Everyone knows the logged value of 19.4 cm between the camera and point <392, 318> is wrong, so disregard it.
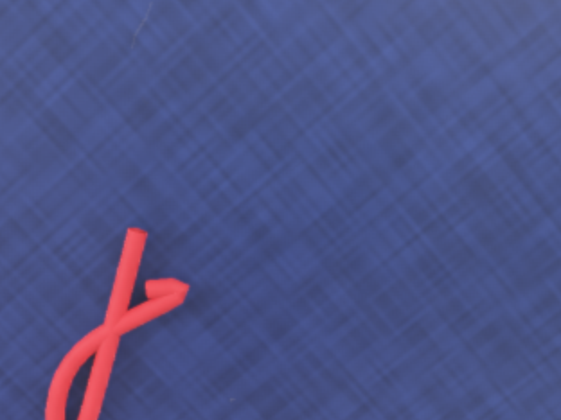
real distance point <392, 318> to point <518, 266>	4.7 cm
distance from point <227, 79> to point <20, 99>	6.8 cm
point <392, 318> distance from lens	24.5 cm
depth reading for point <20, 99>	22.7 cm
